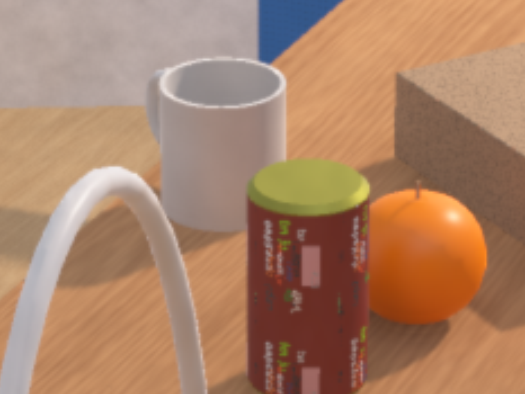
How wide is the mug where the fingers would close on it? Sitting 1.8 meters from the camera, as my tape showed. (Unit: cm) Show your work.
Depth = 180.0 cm (your figure)
Edges: (161, 145), (285, 145)
Size in the image = 285 − 161 = 124 px
Focal length ≈ 3270 px
Actual size = depth × size in the image / focal length = 180.0 × 124 / 3270 = 6.8 cm
